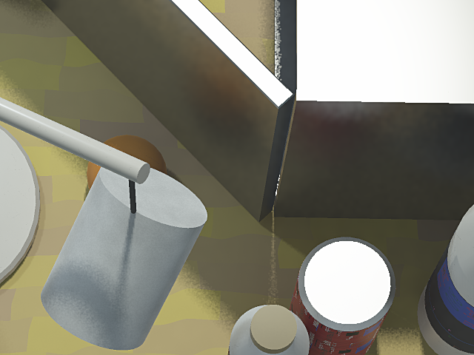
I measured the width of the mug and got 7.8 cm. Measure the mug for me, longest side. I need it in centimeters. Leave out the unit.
12.7

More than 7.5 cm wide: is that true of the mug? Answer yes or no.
yes

